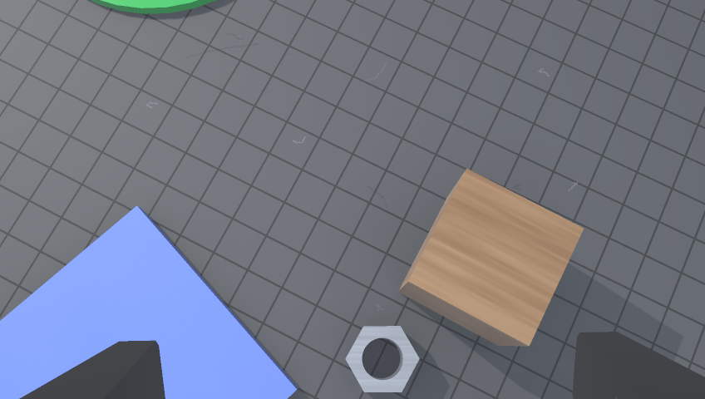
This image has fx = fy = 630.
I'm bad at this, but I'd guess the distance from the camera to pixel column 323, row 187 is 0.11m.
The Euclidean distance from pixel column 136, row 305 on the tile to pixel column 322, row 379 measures 0.062m.
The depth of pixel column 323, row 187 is 0.211m.
